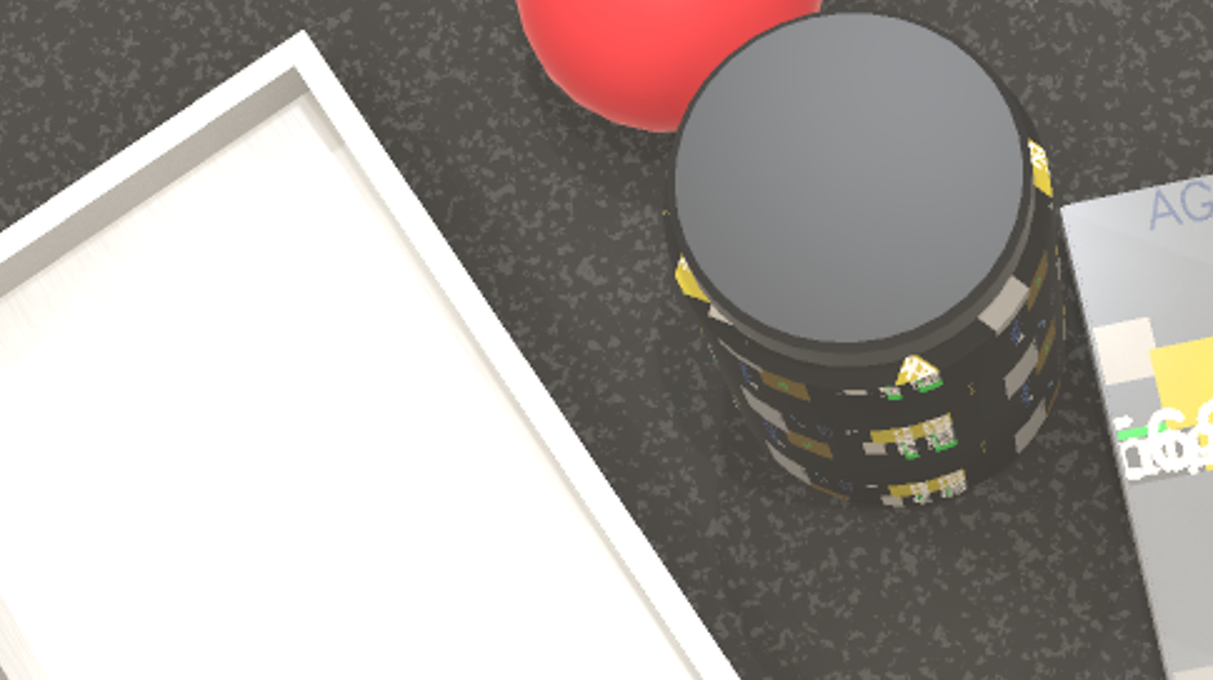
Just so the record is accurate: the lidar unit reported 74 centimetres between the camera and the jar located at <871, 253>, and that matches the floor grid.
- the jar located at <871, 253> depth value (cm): 74
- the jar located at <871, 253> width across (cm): 8.5
